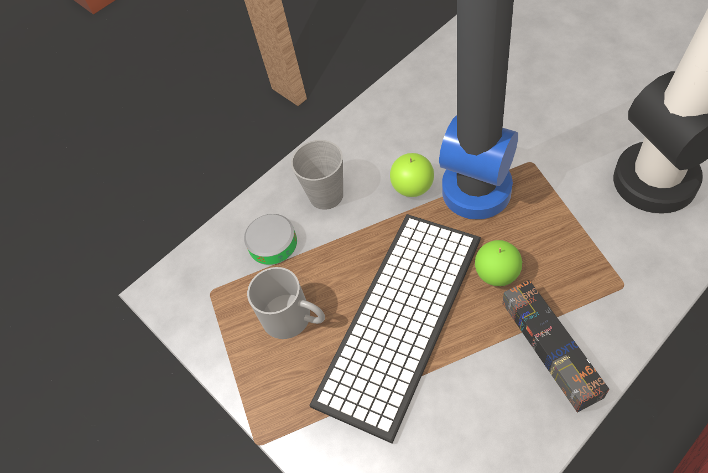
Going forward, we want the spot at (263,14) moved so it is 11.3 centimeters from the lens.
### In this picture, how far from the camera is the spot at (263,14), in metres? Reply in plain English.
Looks like 2.073 m.

